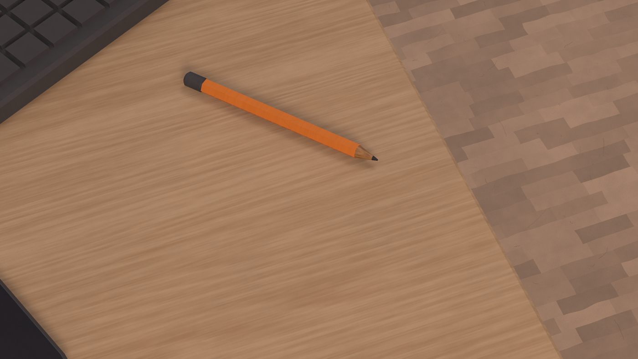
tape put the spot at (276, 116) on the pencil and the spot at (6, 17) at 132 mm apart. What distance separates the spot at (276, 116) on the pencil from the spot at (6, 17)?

132 mm

